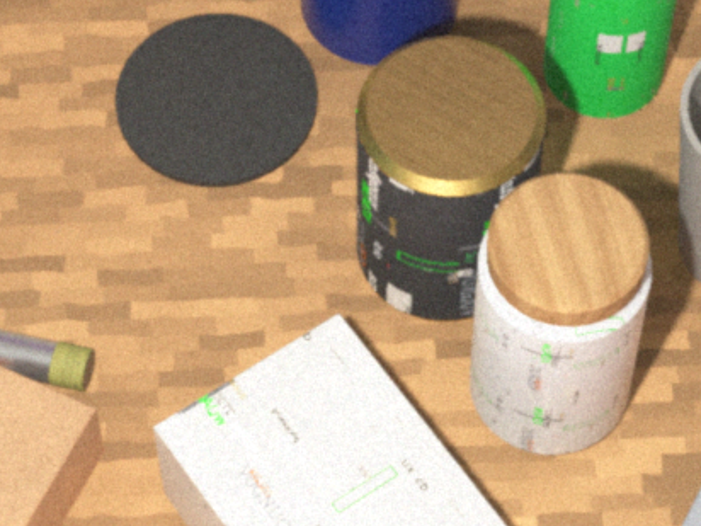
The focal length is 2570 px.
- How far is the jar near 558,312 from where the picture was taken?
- 93.9 cm
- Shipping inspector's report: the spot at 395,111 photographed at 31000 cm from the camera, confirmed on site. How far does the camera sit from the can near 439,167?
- 98.2 cm
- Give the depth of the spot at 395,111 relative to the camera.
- About 99.5 cm, going by the photo. Is 31000 cm a typo?
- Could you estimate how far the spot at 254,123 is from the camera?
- 111.8 cm
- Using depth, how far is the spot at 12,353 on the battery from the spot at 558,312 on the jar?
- 24 cm
